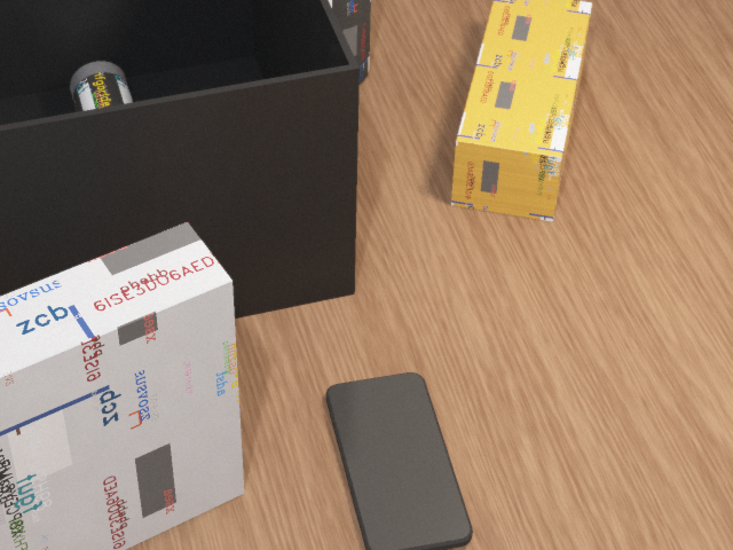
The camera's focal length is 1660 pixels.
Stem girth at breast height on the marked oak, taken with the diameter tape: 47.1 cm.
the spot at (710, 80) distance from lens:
144.2 cm
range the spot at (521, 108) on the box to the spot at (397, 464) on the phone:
32.6 cm
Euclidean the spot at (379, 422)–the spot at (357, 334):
9.2 cm
